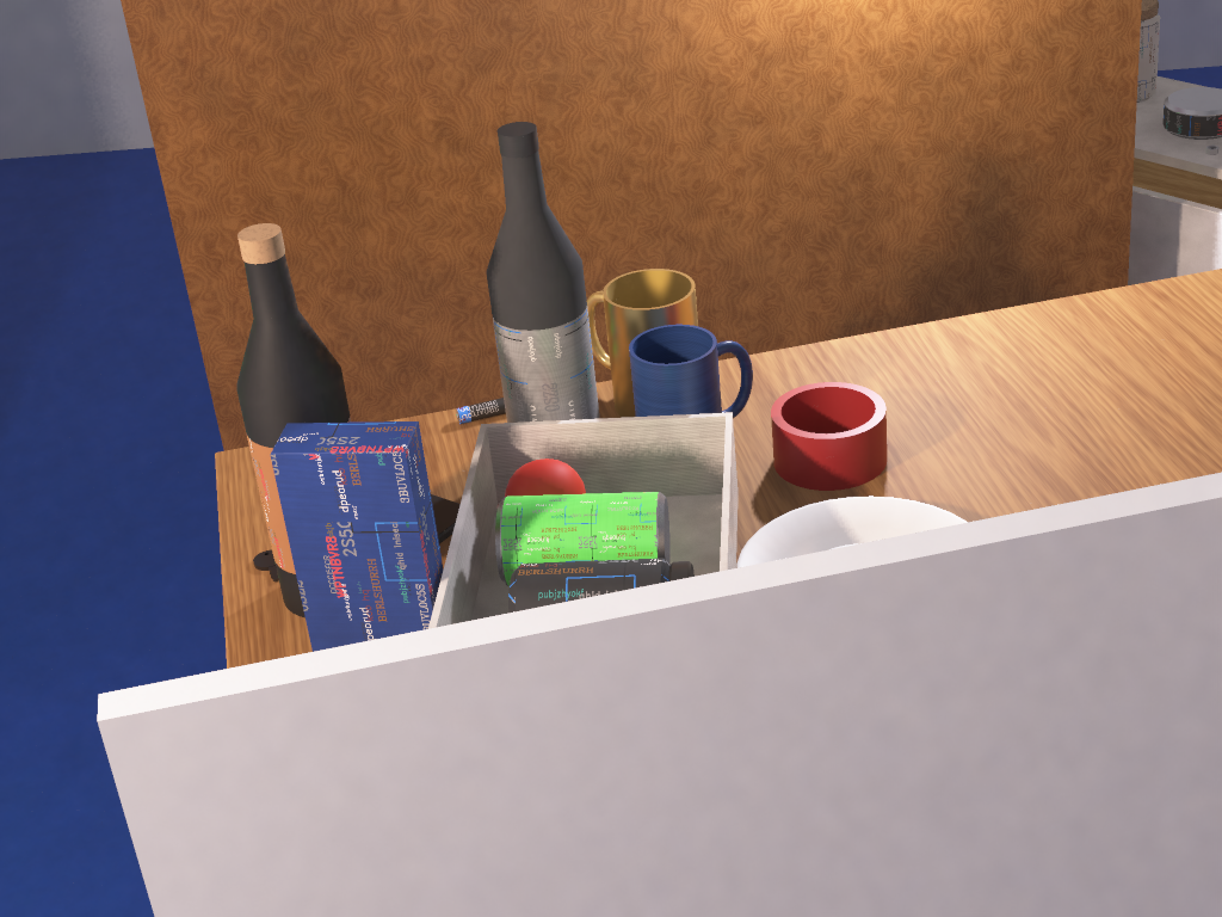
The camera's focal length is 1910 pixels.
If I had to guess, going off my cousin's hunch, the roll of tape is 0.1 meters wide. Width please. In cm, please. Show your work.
Distance from the camera ≈ 152.7 cm
Edge pixels: (773, 437), (886, 435)
Size in the image = sqrt((886 - 773)^2 + (437 - 435)^2) = 113 px
True size = distance from the camera * size in the image / focal length = 152.7 * 113 / 1910 = 9.0 cm
